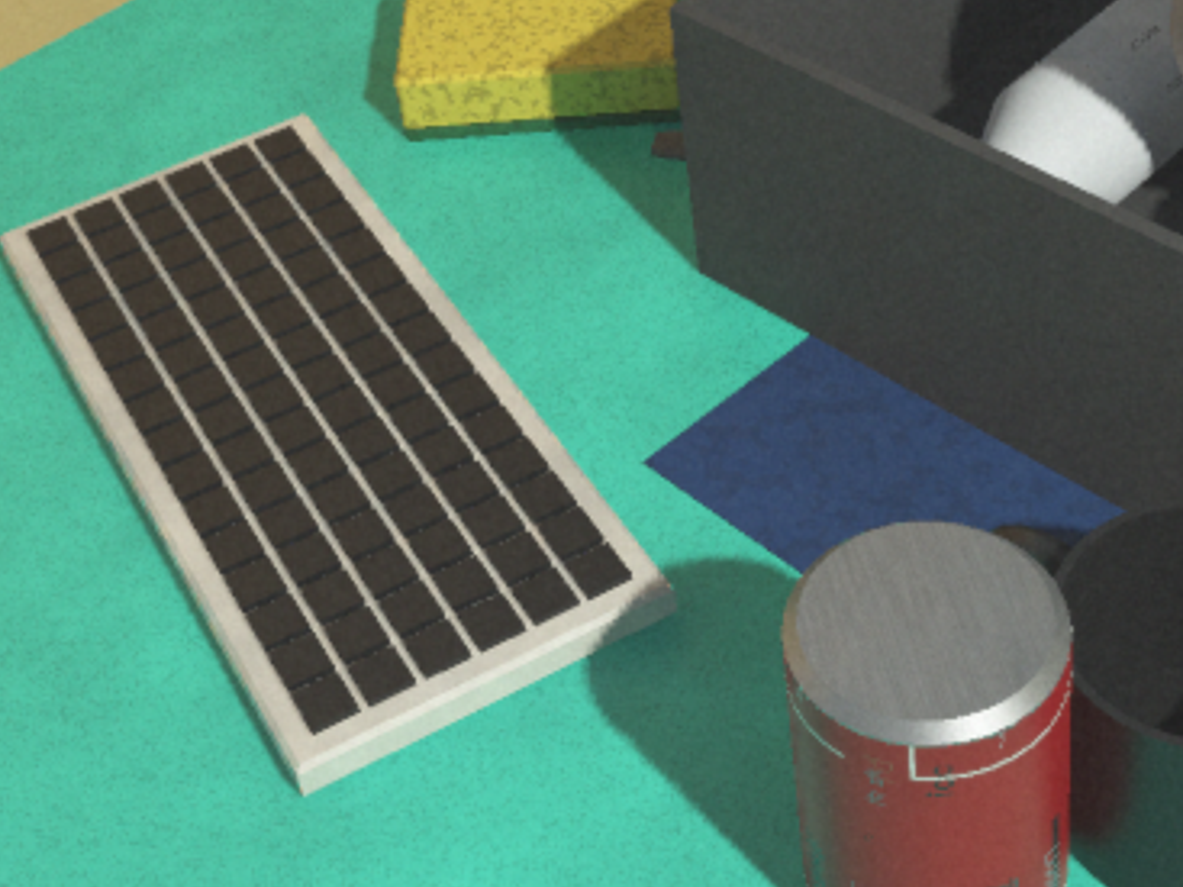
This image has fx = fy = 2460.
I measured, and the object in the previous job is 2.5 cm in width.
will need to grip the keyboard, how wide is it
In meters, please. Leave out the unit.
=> 0.128
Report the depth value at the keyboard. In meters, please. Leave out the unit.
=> 0.834
